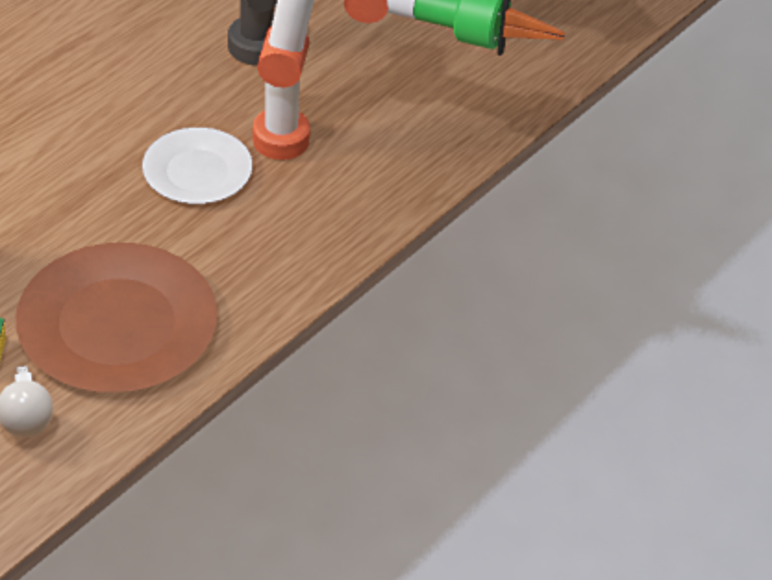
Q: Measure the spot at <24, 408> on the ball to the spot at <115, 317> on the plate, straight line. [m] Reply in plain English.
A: That's roughly 0.22 metres.
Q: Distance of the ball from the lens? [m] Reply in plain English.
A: About 2.27 metres.
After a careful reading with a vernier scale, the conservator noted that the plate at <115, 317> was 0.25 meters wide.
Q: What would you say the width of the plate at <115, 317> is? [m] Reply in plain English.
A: I'll go with the given 0.25 metres.
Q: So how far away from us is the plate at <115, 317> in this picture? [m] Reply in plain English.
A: 2.49 metres.
